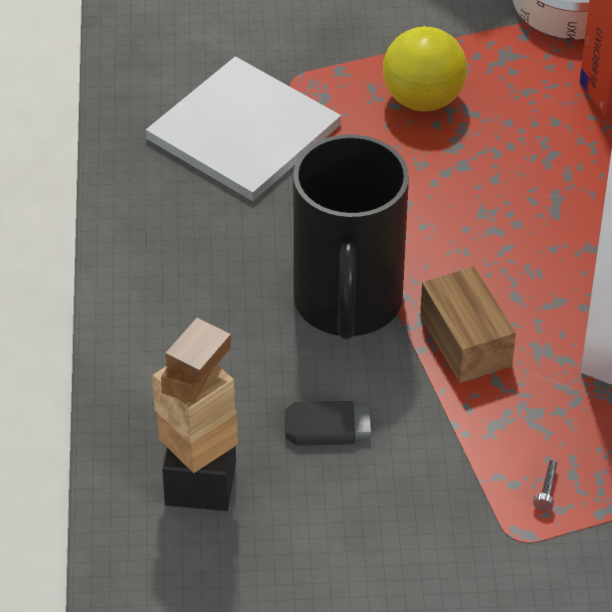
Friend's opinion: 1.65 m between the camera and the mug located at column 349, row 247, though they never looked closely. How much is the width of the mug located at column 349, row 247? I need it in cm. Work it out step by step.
Distance from the camera ≈ 139.9 cm
Edge pixels: (294, 236), (405, 236)
Size in pixels = 405 - 294 = 111 px
Focal length ≈ 2330 px
Actual size = distance from the camera * size in pixels / focal length = 139.9 * 111 / 2330 = 6.7 cm
